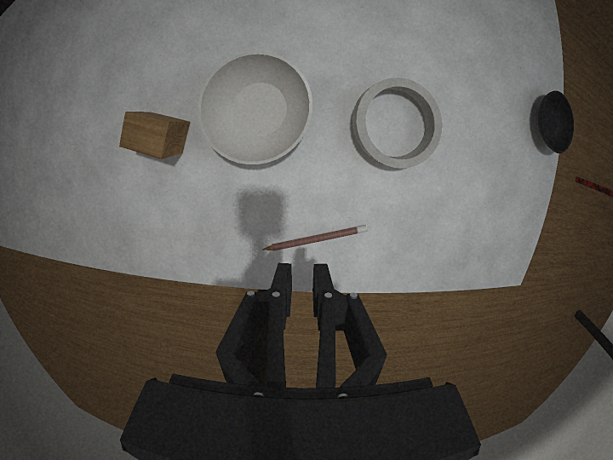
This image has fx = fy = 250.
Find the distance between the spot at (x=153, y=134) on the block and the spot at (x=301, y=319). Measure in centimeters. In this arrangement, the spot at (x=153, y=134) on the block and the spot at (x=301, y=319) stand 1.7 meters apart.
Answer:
170
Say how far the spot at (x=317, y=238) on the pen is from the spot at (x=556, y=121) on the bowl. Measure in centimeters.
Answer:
55.3
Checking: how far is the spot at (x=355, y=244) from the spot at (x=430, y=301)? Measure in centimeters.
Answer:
165.1
